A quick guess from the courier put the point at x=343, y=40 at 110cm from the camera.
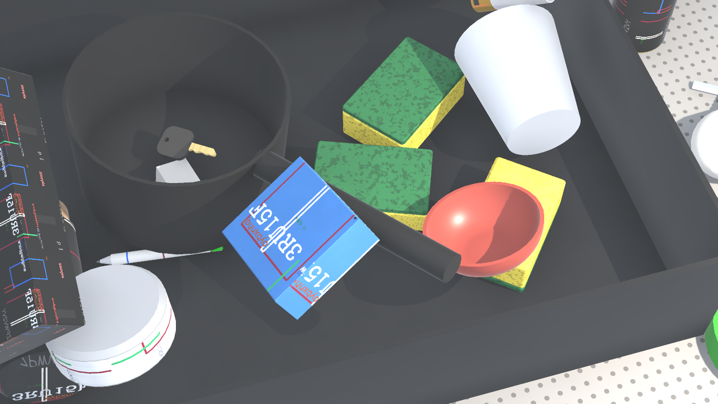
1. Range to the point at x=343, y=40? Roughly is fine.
Around 101cm.
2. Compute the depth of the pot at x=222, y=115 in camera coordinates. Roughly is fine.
Around 95cm.
